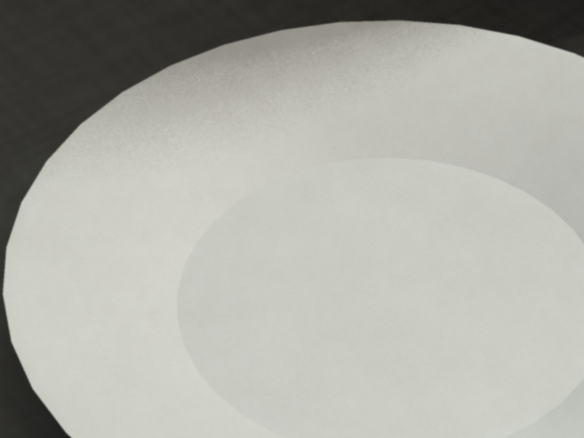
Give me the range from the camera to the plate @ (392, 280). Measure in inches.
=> 20.6 in
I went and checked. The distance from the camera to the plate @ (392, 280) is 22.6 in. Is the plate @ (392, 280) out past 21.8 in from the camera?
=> yes
